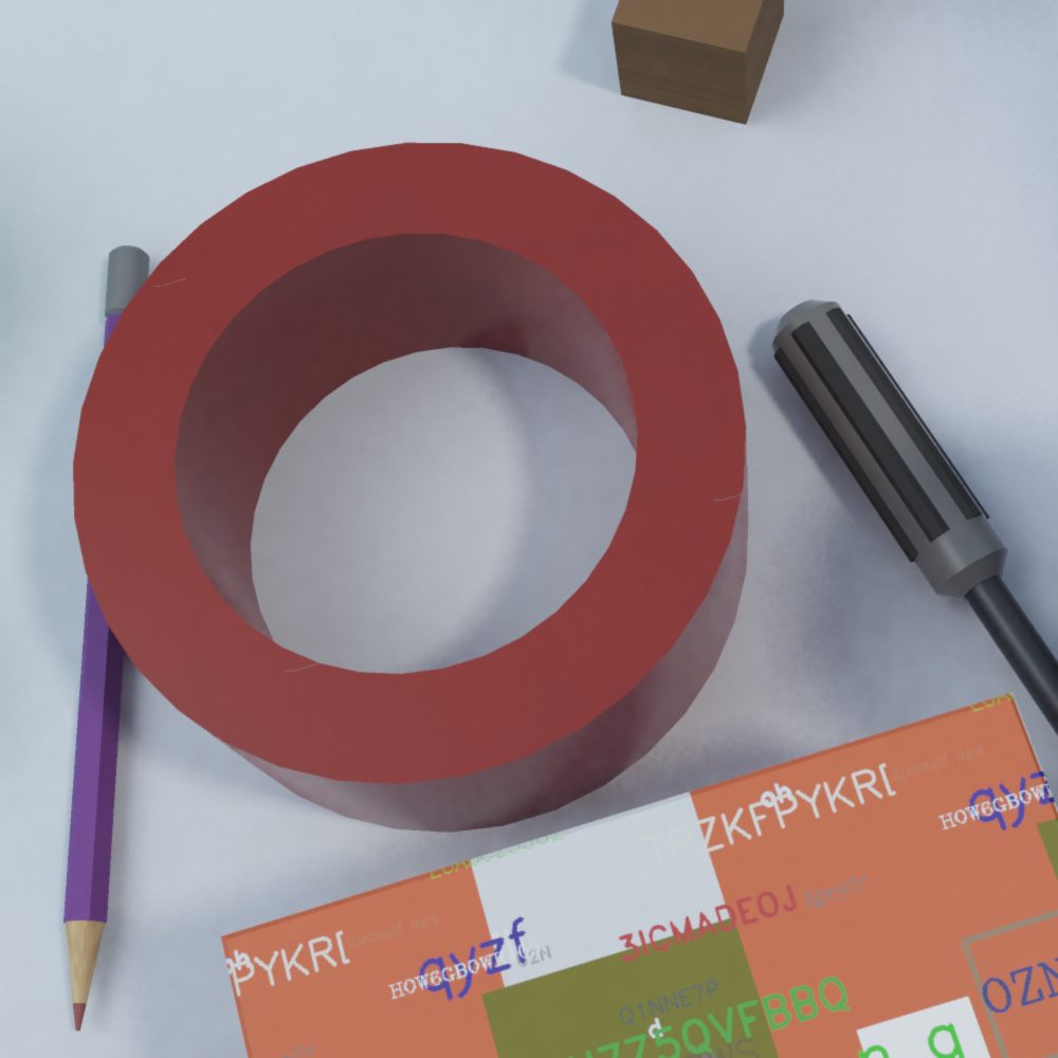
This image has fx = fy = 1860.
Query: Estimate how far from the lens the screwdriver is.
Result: 323 millimeters
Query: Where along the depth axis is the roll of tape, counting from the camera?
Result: 334 millimeters
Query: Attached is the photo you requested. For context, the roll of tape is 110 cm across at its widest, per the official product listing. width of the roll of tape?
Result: It looks closer to 110 millimeters, so I'd double-check that 110 cm.
